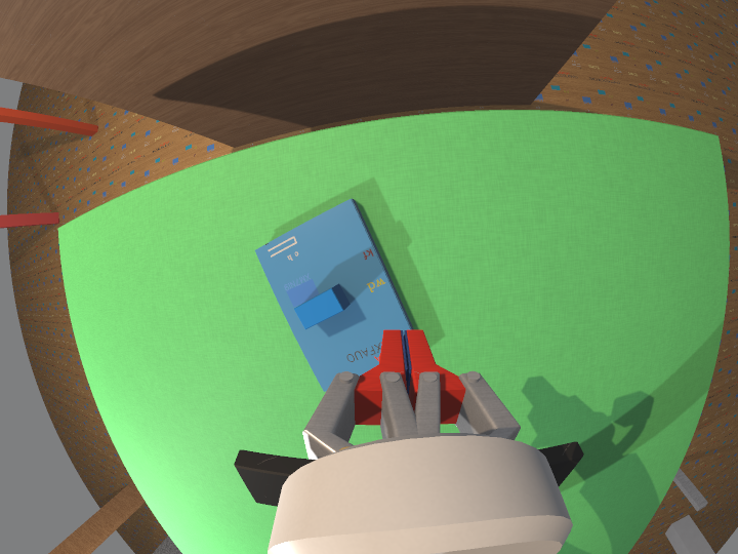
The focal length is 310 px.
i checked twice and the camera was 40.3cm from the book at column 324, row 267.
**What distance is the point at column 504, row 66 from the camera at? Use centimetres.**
88

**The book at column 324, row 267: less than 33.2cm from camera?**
No

